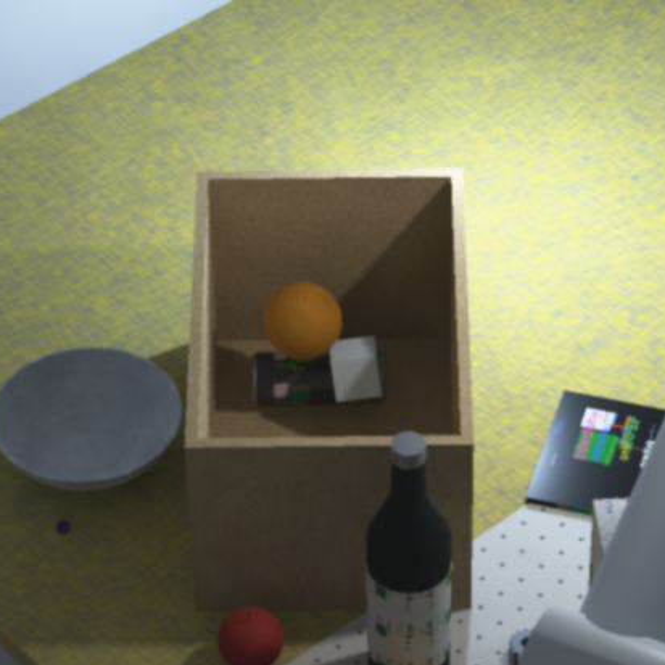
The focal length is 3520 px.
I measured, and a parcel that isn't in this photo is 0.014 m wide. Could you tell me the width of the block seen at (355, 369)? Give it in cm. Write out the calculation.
Depth: about 341.6 cm
Edge pixels: (332, 372), (377, 365)
Apparent span = sqrt((377 - 332)^2 + (372 - 365)^2) = 46 px
Physical span = depth * apparent span / focal length = 341.6 * 46 / 3520 = 4.5 cm
